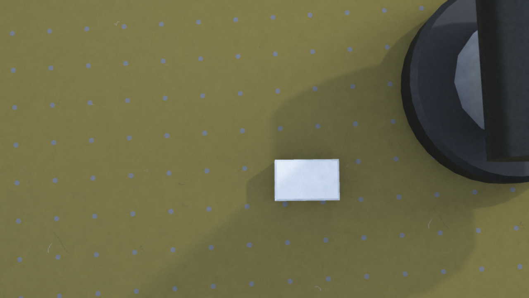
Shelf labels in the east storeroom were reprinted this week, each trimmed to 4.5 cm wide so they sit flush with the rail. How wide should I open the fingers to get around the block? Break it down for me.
Depth ≈ 40.3 cm
Endpoints: (306, 159), (307, 200)
Span in pixels = √((307 - 306)² + (200 - 159)²) = 41 px
Focal length ≈ 630 px
Actual span = depth · span in pixels / focal length = 40.3 · 41 / 630 = 2.6 cm
